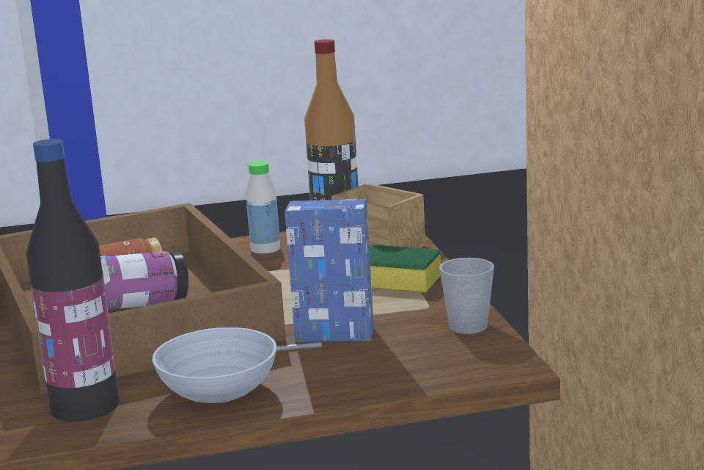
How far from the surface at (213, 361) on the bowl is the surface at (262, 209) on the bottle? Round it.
0.4 metres
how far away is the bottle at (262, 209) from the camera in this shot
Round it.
1.8 metres
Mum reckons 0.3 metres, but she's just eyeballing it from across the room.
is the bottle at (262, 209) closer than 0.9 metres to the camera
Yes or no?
No
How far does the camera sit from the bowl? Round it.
1.4 metres
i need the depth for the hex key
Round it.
1.4 metres
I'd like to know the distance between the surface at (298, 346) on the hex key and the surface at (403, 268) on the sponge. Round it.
0.2 metres
